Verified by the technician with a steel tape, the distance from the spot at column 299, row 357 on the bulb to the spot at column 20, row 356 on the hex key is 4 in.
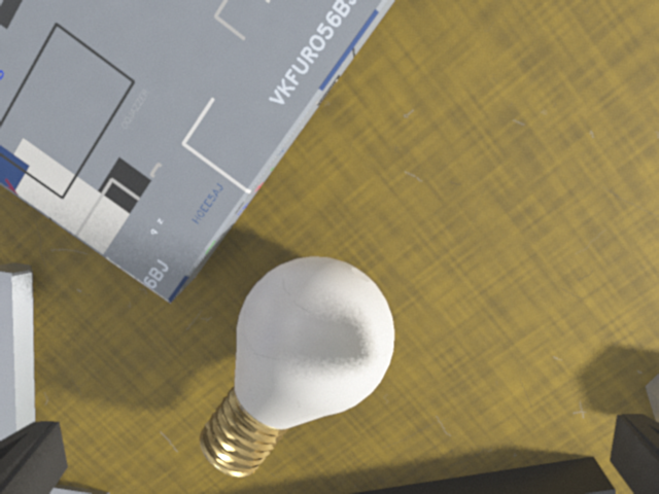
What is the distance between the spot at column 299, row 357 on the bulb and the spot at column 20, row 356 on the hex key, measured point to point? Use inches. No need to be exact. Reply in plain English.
It's 4 in, as stated.
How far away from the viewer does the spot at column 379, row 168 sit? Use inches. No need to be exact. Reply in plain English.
6 in from the camera.
